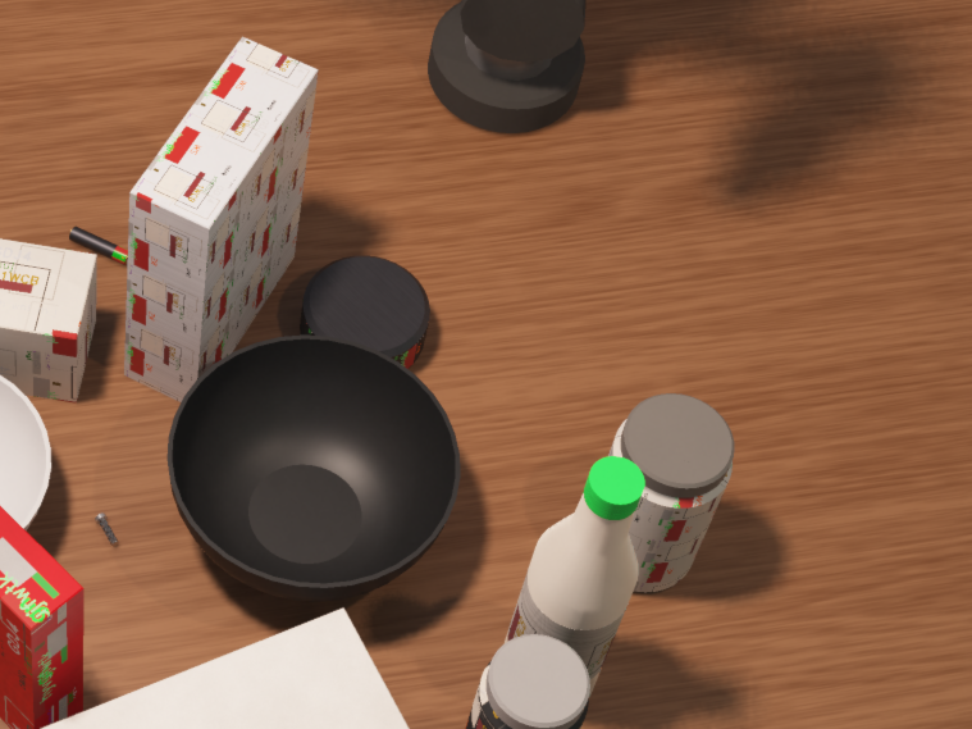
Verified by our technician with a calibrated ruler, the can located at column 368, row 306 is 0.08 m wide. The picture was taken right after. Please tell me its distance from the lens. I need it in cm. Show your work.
Actual size ~ 8.0 cm (given)
Edges: (308, 286), (428, 323)
Size in the image = sqrt((428 - 308)**2 + (323 - 286)**2) = 126 px
Focal length ~ 2330 px
Distance = focal length * actual size / size in the image = 2330 * 8.0 / 126 = 147.9 cm
